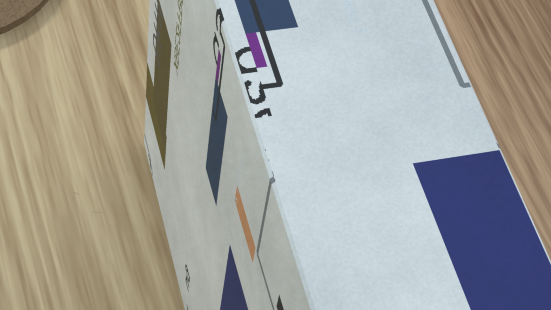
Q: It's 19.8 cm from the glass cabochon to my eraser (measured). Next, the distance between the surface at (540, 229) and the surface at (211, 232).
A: around 104.3 cm
